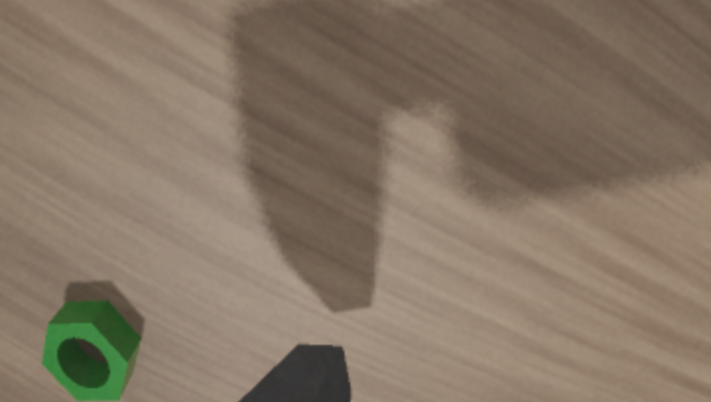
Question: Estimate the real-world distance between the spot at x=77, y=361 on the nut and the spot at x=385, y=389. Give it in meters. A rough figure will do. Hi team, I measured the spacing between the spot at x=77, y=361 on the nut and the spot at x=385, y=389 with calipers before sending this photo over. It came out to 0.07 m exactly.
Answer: 0.07 m

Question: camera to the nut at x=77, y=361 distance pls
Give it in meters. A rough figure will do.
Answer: 0.13 m

